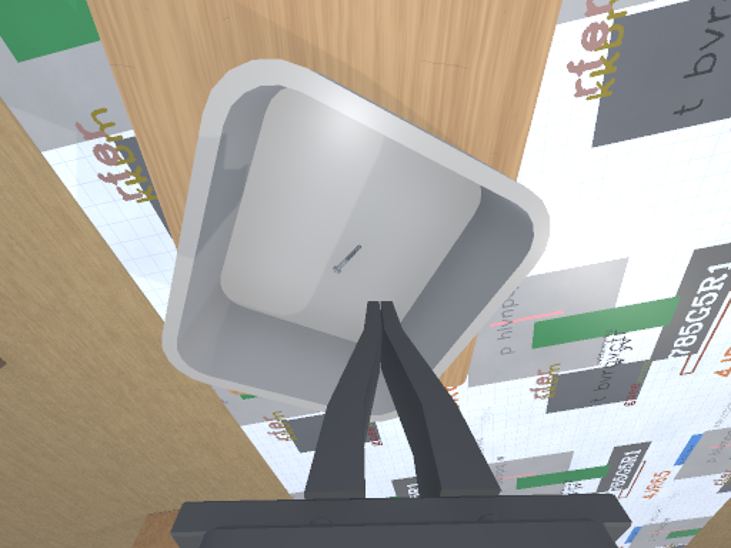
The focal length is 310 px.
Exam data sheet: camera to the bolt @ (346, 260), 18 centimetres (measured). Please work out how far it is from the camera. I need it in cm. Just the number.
18
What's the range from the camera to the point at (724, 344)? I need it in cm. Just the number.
24.2
